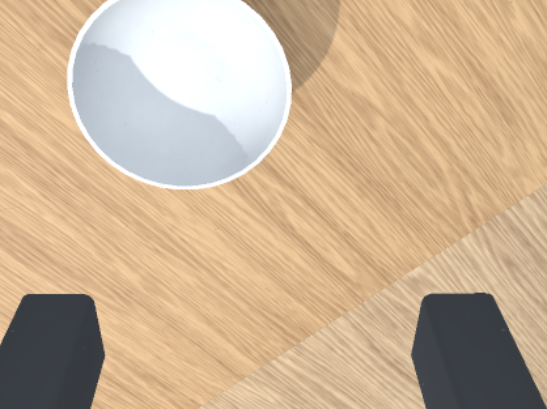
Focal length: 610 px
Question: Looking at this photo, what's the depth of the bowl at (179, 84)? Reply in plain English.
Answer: The z-distance from the camera to the bowl at (179, 84) is 41.2 centimetres.

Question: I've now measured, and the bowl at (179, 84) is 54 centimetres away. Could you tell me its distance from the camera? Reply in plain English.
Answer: Seen from the camera, the bowl at (179, 84) lies at a depth of 54 centimetres.

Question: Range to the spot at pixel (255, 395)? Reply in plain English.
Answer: The depth of the spot at pixel (255, 395) is 259 centimetres.

